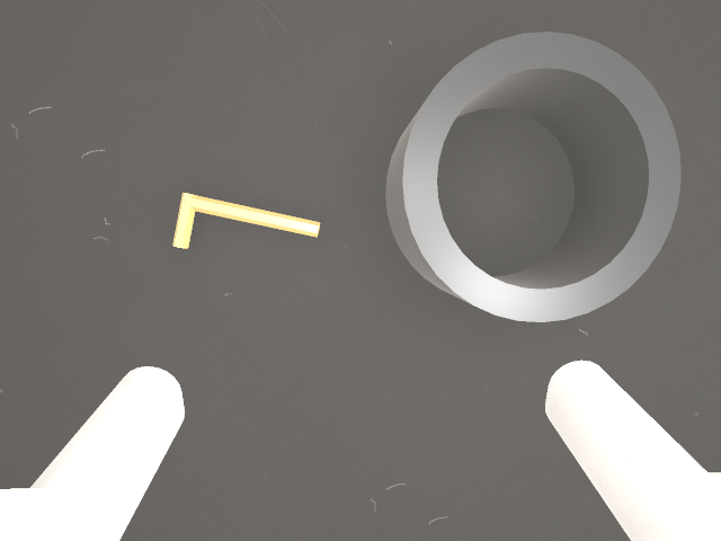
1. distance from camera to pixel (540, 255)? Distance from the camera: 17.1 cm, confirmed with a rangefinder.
17.1 cm.
